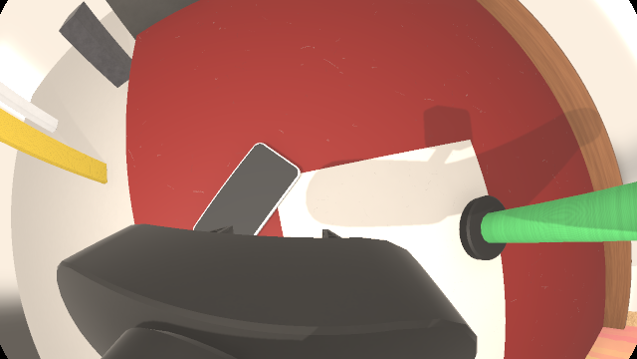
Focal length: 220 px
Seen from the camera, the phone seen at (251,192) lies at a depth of 26 cm.
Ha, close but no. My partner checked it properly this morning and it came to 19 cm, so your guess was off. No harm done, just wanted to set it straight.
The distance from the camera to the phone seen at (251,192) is 19 cm.
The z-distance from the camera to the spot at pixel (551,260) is 18 cm.
